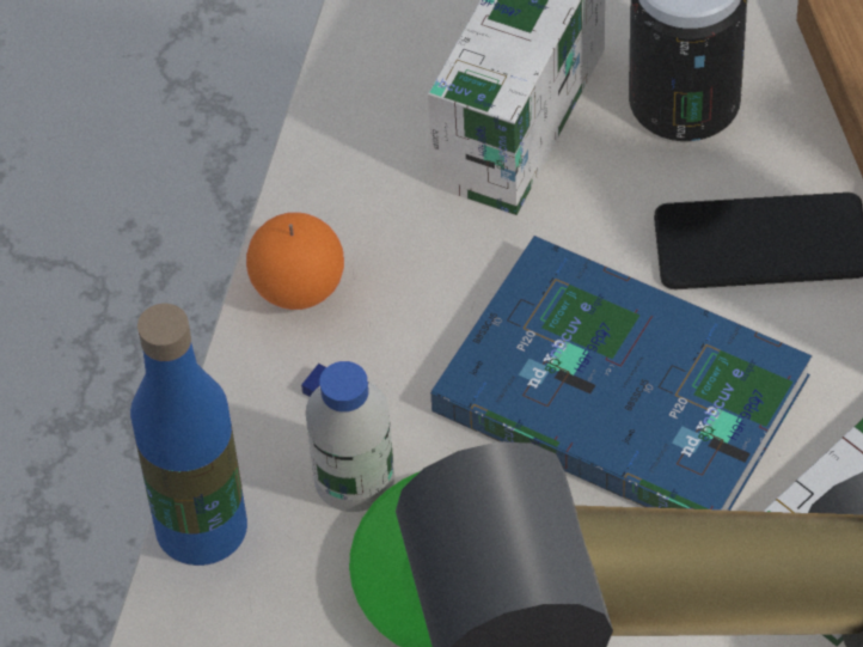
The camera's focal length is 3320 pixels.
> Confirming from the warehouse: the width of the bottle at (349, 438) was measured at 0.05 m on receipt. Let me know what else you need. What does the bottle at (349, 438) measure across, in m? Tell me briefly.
Using the given value, 0.05 m.
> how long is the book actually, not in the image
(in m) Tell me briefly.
0.2 m end to end.
